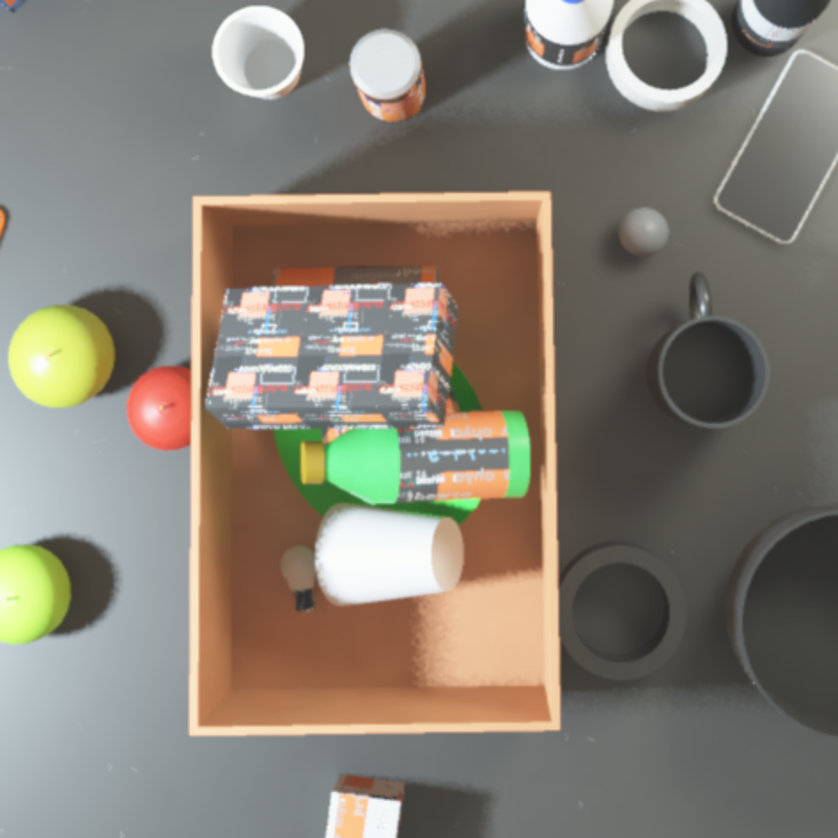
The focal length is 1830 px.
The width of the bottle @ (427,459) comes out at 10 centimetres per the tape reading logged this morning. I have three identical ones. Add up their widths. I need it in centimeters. It works out to 30 centimetres.
